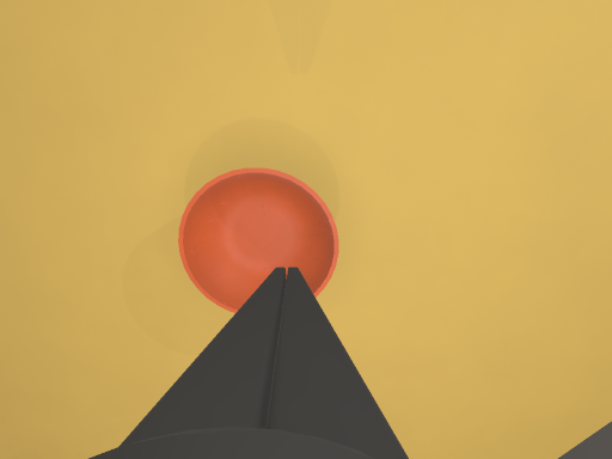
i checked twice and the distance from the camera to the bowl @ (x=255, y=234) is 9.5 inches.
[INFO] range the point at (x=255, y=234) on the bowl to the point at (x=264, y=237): 0.3 inches
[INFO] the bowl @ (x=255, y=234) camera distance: 9.5 inches
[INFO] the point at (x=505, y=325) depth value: 10.6 inches
